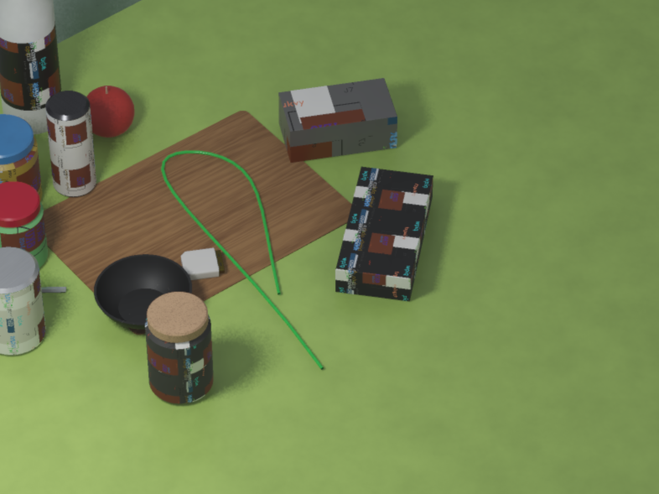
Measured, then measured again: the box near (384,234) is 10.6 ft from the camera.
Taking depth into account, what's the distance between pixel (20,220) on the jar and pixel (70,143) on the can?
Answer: 0.5 ft
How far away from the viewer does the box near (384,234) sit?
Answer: 10.6 ft
